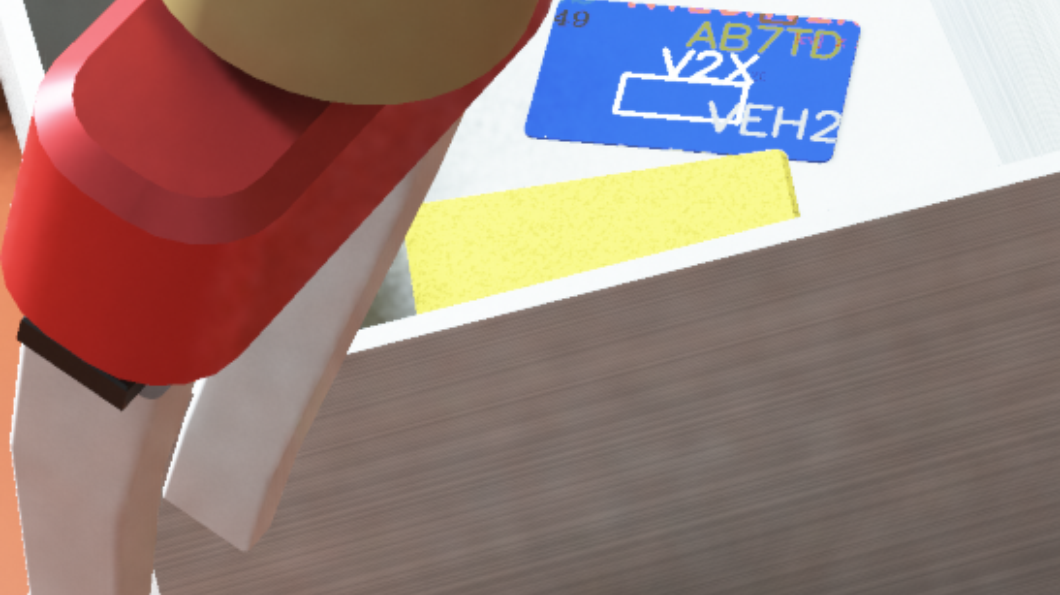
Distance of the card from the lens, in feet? Roughly 4.6ft.
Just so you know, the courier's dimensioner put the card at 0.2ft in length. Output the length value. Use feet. You said it's 0.2ft.
